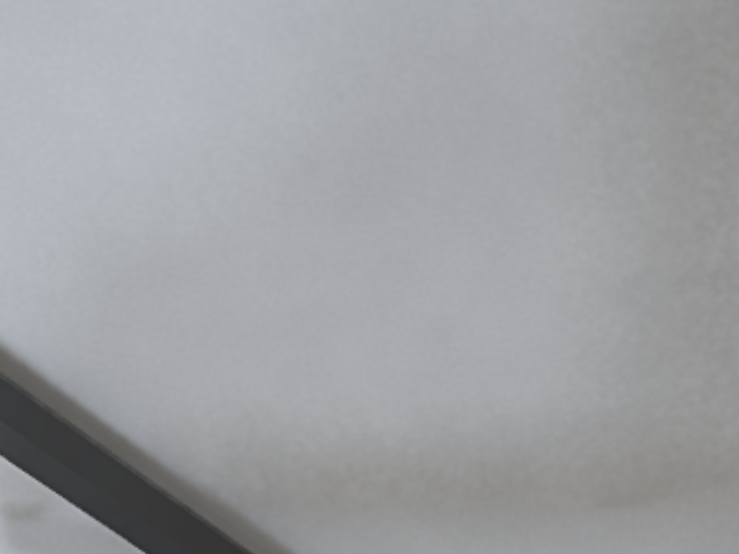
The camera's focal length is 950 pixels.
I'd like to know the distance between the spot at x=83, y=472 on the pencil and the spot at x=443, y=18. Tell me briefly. I get 77 mm.
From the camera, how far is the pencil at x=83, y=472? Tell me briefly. 129 mm.
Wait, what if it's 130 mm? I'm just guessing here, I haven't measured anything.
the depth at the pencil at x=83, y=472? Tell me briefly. The depth is 129 mm.
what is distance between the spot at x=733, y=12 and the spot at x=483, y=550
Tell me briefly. I get 89 mm.
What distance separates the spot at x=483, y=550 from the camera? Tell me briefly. The camera is 159 mm from the spot at x=483, y=550.
